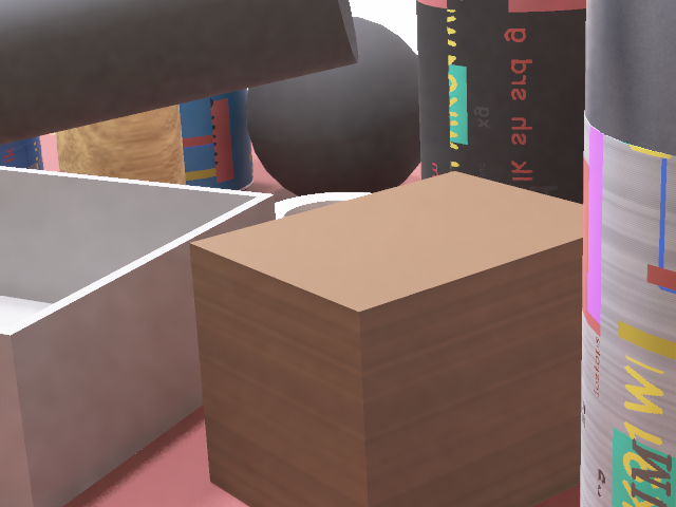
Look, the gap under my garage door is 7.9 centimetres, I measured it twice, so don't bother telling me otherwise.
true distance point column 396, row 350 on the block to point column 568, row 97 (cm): 14.5
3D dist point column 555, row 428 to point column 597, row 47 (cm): 12.7
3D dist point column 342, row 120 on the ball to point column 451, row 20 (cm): 8.5
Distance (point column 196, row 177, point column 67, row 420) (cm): 20.7
